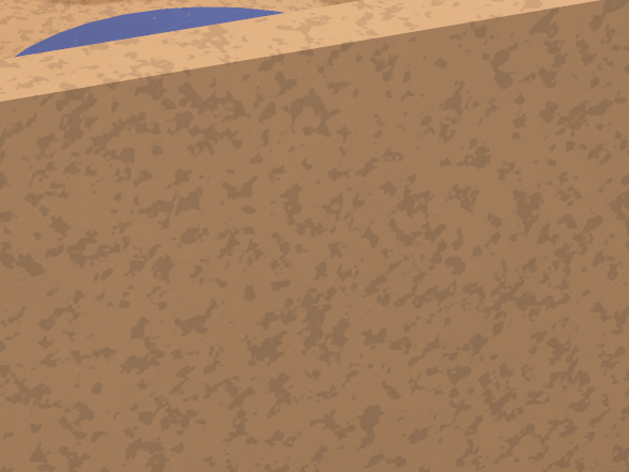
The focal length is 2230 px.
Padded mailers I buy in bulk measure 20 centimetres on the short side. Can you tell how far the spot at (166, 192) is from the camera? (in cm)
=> around 35.3 centimetres
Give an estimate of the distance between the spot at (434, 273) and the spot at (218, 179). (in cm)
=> around 4.8 centimetres
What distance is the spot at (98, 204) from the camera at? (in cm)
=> around 34.9 centimetres
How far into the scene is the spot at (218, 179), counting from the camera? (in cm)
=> around 35.6 centimetres
